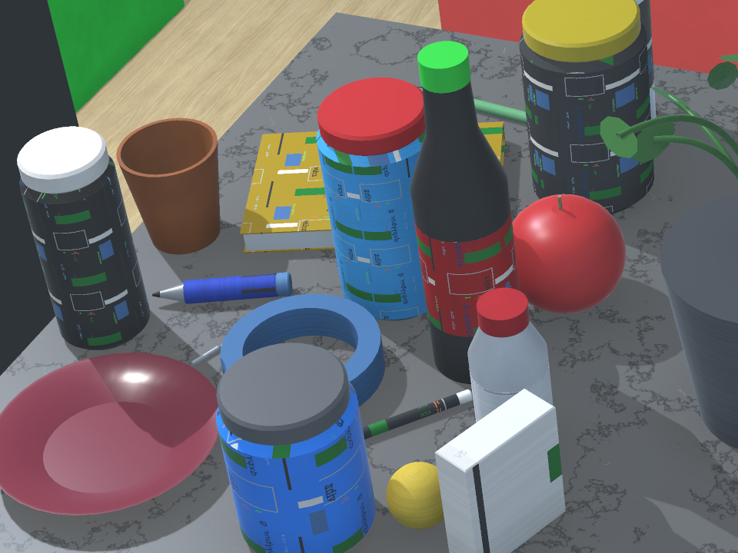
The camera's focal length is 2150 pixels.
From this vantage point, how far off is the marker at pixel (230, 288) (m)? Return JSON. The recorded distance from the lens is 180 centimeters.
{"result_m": 1.8}
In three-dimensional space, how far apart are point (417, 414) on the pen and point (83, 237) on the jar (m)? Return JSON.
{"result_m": 0.3}
